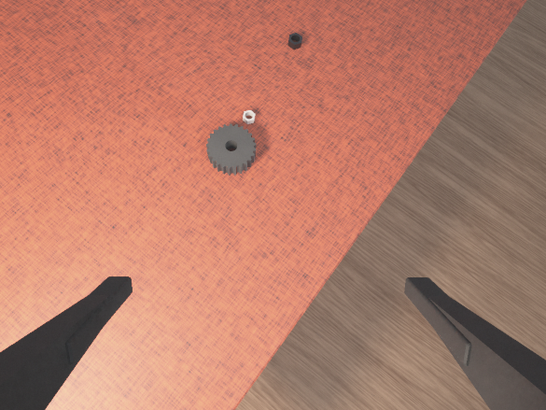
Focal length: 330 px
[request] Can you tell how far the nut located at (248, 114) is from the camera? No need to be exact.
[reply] Estimated at 15 inches.
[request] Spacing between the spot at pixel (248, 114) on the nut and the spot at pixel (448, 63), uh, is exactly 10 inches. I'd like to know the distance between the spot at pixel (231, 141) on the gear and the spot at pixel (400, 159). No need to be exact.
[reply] Straight line: 7 inches.
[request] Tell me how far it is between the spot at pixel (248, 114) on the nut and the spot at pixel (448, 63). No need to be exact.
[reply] It comes to 10 inches.
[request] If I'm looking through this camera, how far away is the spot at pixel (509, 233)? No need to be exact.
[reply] The depth is 40 inches.
